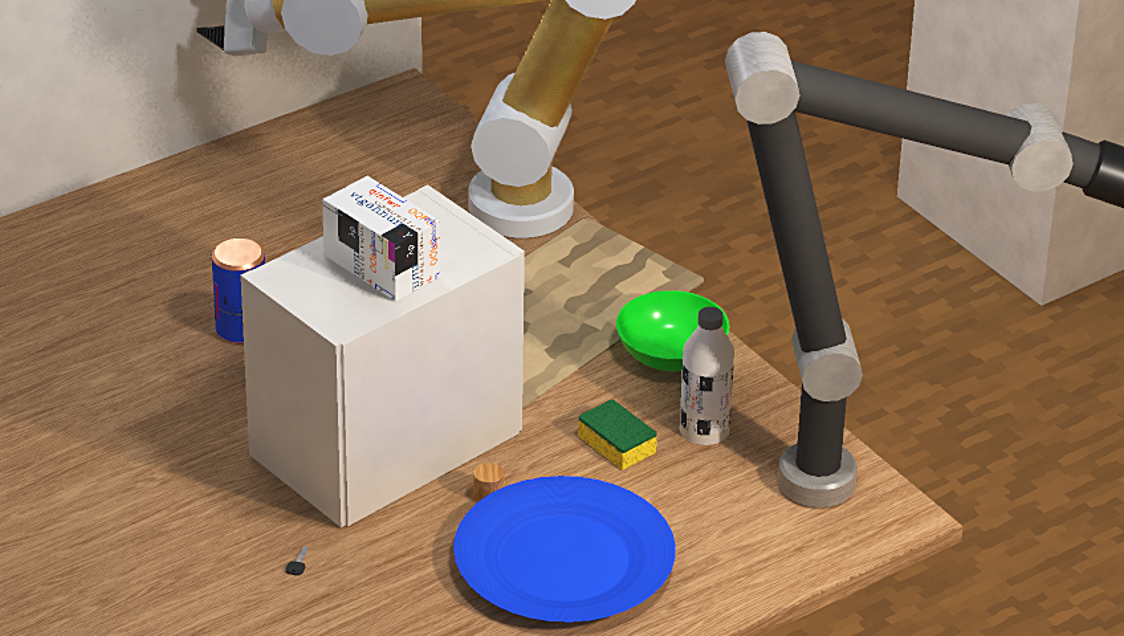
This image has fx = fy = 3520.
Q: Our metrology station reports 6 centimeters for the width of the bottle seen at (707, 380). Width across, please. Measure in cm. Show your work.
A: True size ≈ 6.0 cm (as stated)
There's nothing to calculate: the width is 6.0 cm.
